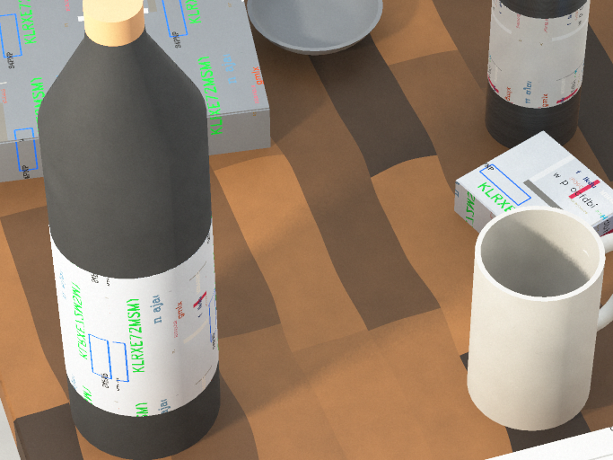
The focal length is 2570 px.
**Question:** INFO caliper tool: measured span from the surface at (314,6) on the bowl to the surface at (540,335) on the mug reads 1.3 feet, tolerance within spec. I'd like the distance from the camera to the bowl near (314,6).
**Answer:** approximately 5.7 feet

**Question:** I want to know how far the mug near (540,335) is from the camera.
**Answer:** approximately 4.7 feet

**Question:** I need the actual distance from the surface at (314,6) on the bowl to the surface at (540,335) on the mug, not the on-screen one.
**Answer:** 1.3 feet

